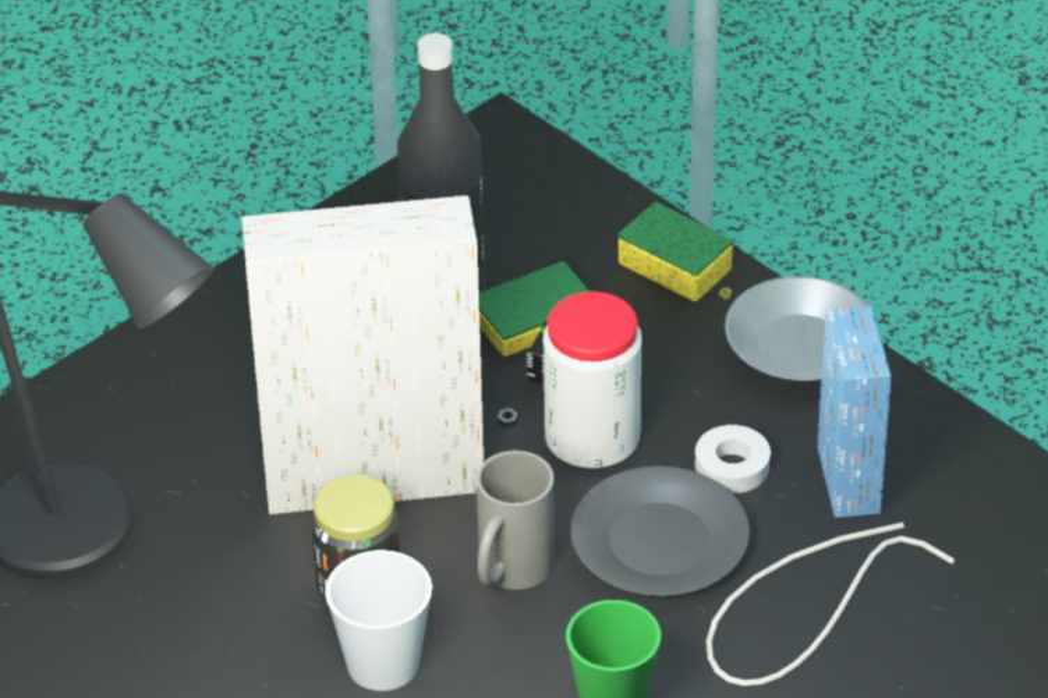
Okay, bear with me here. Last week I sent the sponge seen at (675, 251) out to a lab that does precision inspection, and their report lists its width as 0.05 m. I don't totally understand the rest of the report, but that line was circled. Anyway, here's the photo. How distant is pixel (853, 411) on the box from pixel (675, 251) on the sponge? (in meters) Straight line: 0.26 m.
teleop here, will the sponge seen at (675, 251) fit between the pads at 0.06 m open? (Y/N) Y
